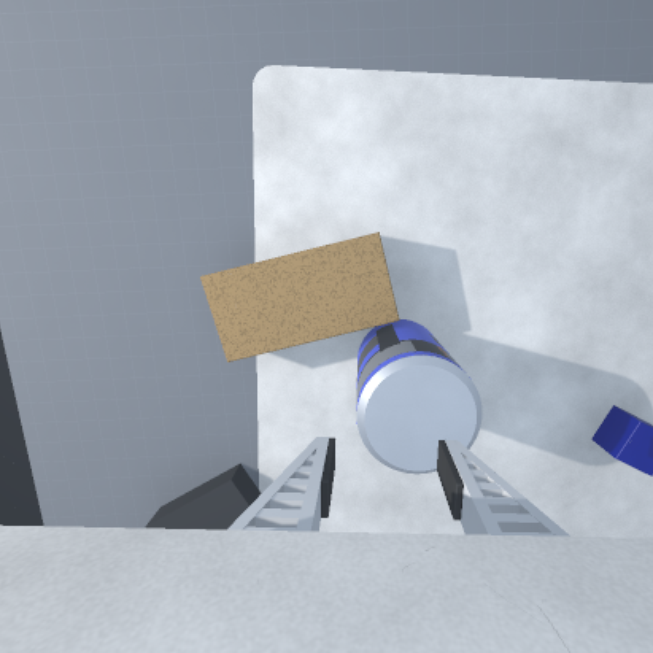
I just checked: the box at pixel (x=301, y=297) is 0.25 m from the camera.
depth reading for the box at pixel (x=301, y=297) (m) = 0.25
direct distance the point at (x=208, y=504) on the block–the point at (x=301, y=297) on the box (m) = 0.17
